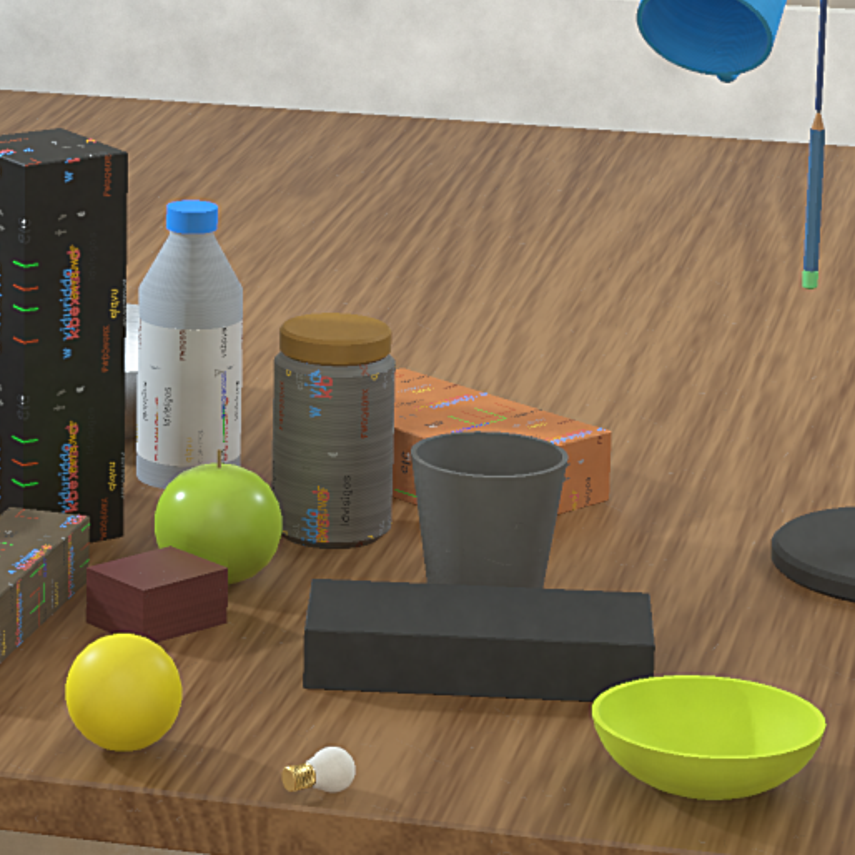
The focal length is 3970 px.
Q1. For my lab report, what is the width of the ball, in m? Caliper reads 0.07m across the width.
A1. 0.07m

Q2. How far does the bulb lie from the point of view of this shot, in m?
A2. 2.38m

